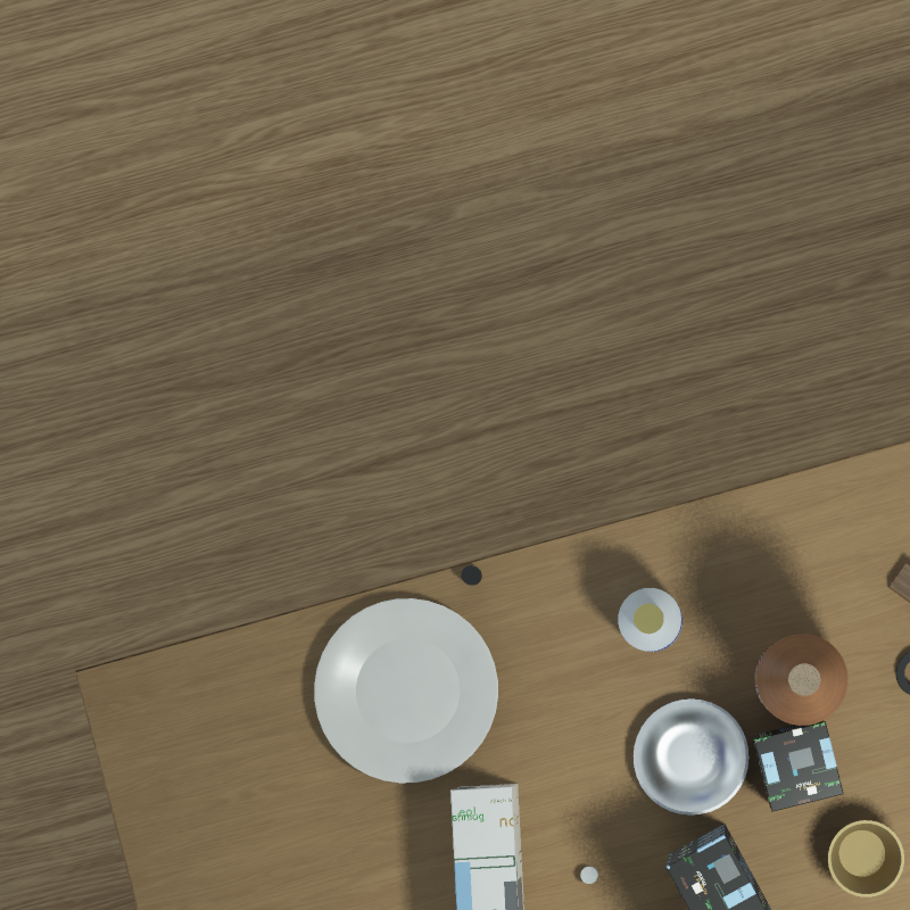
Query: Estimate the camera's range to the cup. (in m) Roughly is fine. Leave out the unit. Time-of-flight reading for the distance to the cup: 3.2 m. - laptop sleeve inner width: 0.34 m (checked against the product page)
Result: 3.2
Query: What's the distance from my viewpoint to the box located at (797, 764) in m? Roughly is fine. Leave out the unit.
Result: 3
